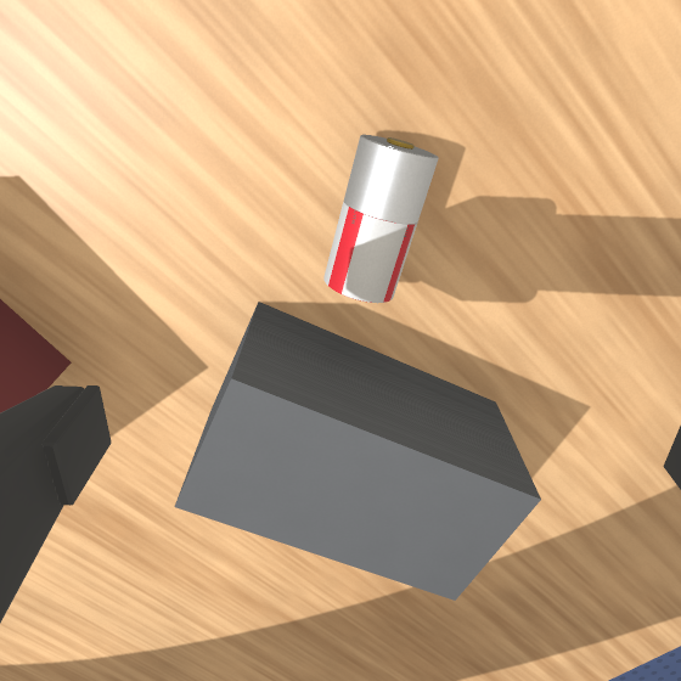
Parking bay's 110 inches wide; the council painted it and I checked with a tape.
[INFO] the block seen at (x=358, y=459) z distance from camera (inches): 6.7
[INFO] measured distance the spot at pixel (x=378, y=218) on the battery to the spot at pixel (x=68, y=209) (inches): 4.5
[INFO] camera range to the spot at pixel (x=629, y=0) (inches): 6.5
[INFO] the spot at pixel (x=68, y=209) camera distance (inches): 7.6
